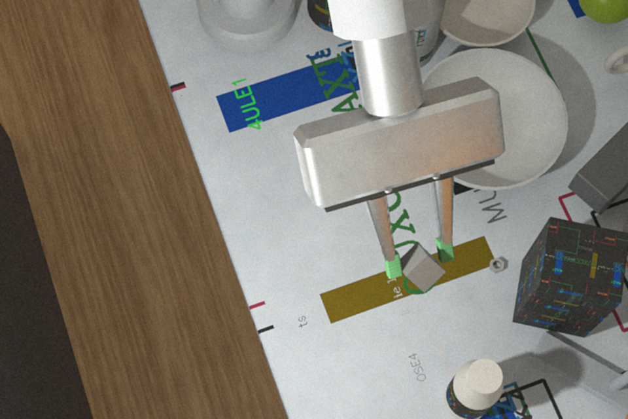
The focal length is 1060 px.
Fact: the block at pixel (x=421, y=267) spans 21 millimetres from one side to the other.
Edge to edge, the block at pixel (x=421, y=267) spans 21 millimetres.
